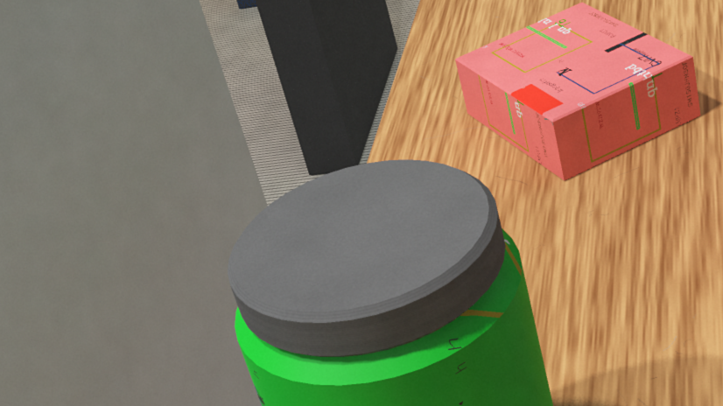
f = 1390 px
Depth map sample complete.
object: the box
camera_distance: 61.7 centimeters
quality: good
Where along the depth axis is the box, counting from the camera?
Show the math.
Distance = 61.7 cm (given)
There's nothing to calculate: the depth is 61.7 cm.
